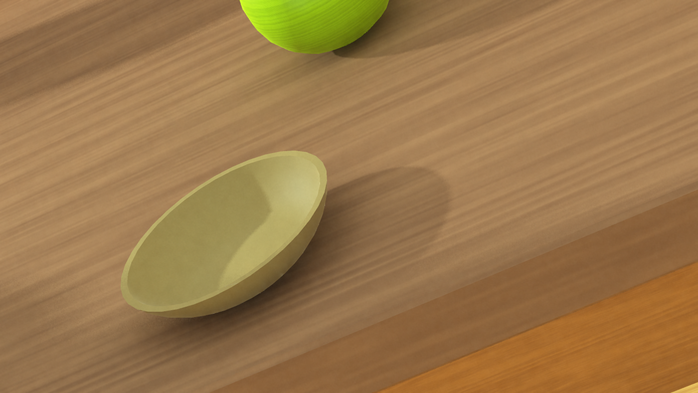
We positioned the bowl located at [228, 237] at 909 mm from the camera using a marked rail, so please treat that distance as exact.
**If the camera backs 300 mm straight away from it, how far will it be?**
That would be 1209 mm.

